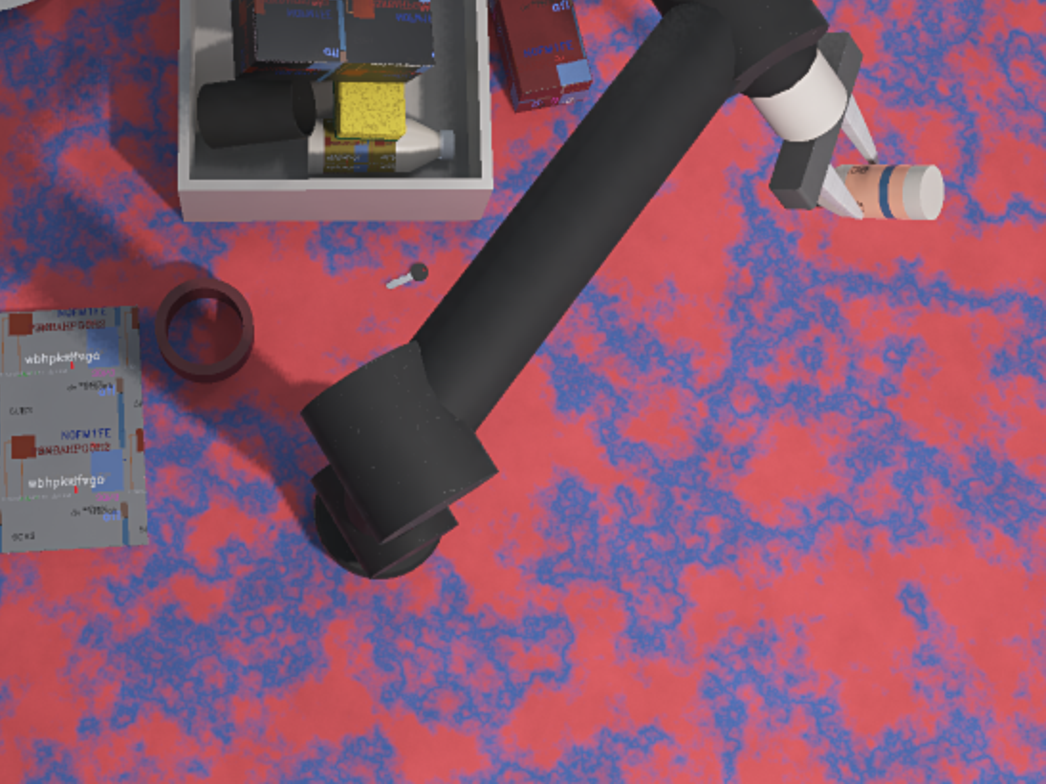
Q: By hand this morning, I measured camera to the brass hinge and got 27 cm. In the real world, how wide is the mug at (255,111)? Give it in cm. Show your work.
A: Depth ≈ 189.2 cm
Endpoints: (252, 81), (260, 142)
Size in pixels = √((260 − 252)² + (142 − 81)²) = 62 px
Focal length ≈ 1940 px
True size = depth × size in pixels ÷ focal length = 189.2 × 62 ÷ 1940 = 6.0 cm
